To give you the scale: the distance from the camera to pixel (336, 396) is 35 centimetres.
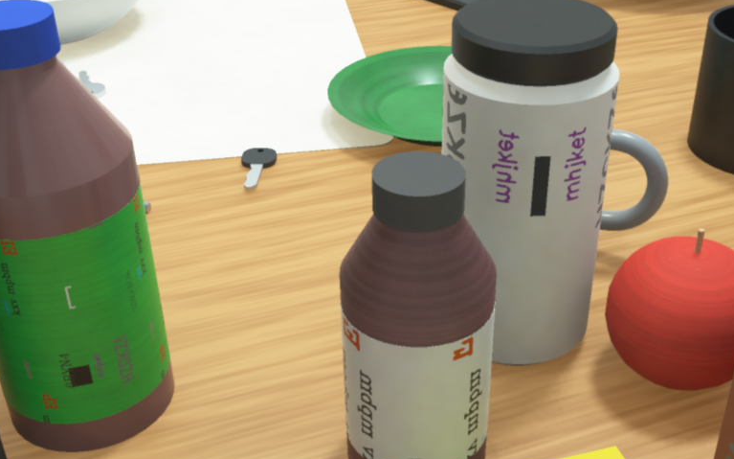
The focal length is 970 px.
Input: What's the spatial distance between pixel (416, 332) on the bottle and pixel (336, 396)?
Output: 9 centimetres
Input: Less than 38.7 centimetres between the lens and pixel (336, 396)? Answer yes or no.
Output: yes
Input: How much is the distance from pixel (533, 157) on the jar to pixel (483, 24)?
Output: 4.5 centimetres
